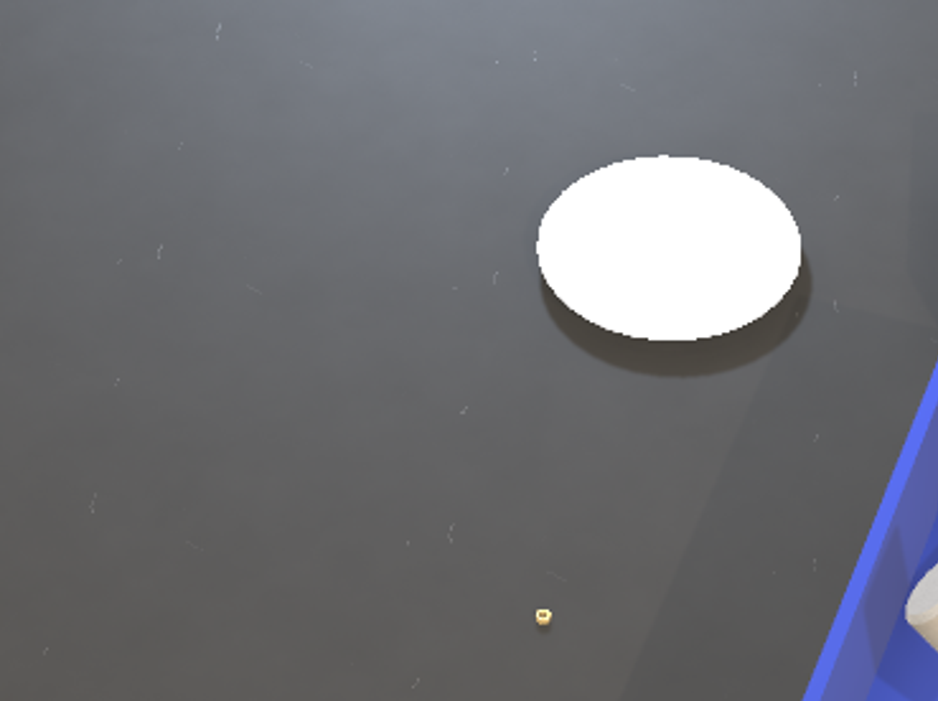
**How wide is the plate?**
0.2 m

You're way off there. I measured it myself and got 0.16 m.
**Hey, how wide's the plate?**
0.16 m

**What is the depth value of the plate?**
2.22 m

